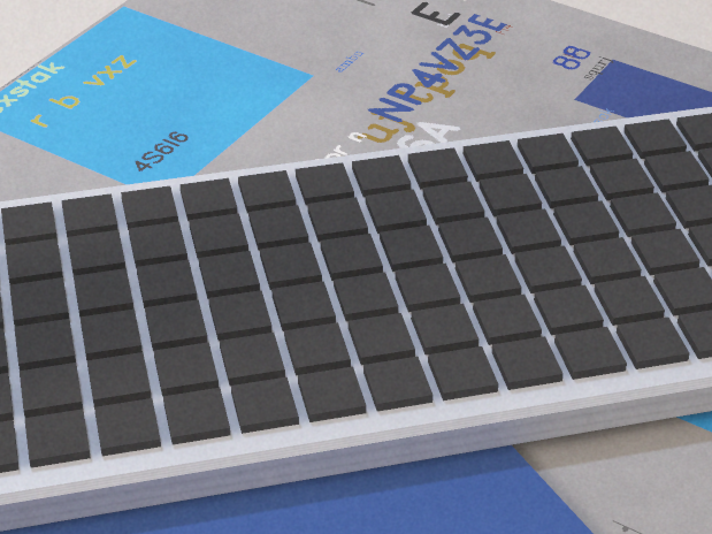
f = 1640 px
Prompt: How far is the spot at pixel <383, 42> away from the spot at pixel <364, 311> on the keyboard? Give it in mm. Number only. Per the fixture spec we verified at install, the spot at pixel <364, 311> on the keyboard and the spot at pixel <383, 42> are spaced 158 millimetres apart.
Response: 158

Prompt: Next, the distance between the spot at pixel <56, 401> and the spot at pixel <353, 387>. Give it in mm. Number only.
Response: 73

